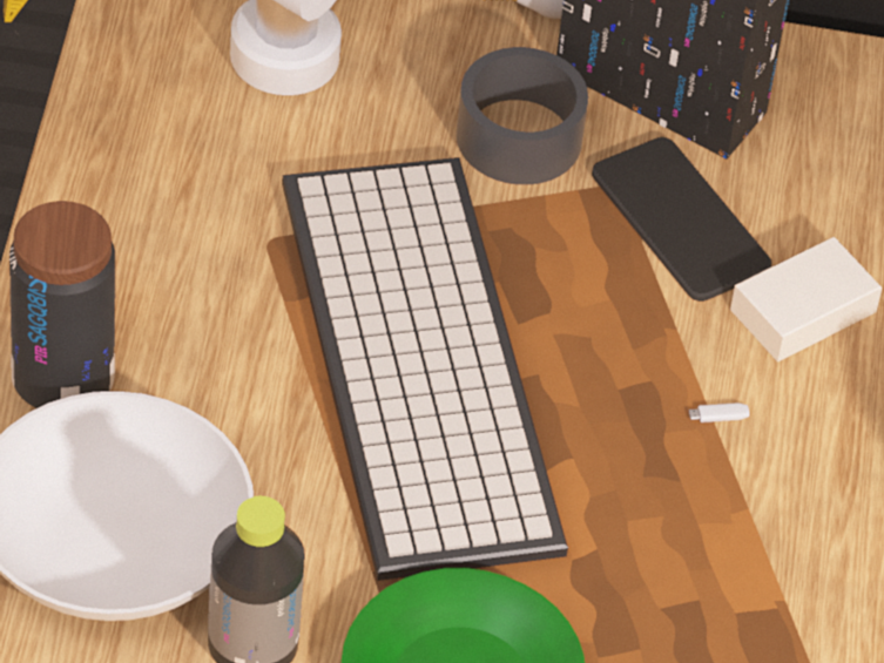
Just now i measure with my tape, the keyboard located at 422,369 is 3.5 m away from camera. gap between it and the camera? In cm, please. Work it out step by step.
Depth ≈ 350.0 cm (your figure)
Answer: 350.0 cm
